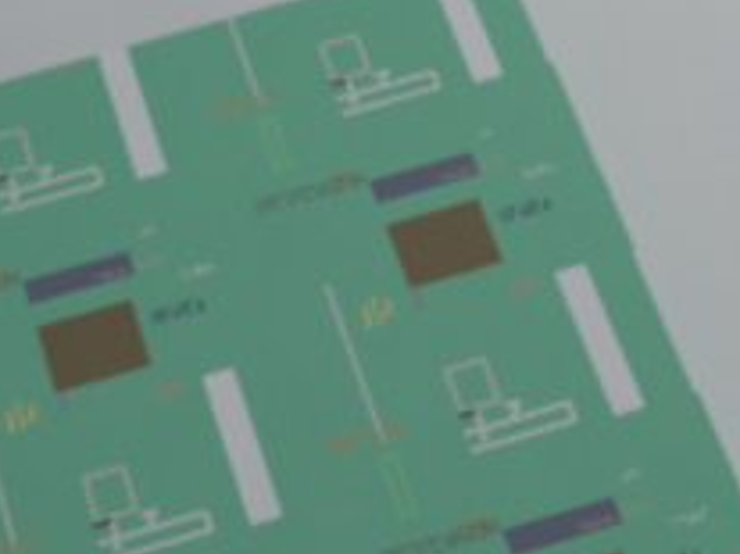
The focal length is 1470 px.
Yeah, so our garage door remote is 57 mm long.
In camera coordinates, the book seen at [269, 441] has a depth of 219 mm.
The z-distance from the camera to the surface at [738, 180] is 255 mm.
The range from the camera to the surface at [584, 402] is 228 mm.
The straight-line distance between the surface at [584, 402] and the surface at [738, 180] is 52 mm.
